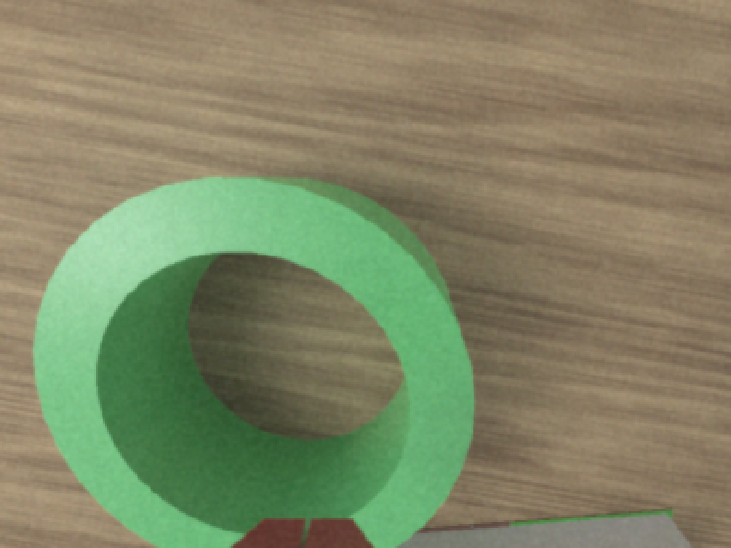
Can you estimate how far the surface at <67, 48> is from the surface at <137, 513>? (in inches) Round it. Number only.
5
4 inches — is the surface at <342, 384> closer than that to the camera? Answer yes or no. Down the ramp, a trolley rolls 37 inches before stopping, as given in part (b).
No
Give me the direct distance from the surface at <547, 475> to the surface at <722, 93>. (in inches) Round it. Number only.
5
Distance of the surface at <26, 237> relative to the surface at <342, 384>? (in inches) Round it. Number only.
4
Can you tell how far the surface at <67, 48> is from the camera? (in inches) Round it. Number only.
6
